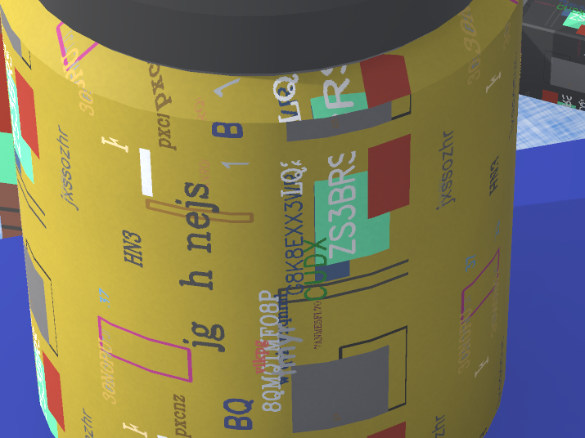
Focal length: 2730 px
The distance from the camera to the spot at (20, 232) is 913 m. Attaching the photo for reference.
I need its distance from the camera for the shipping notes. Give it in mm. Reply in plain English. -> It looks closer to 913 millimeters, so I'd double-check that 913 m.
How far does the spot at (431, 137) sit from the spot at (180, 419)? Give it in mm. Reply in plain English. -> They're about 70 millimeters apart.
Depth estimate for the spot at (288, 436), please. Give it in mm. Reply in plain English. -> It's about 471 millimeters away.
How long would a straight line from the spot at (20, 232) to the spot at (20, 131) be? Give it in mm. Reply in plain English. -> About 452 millimeters apart.
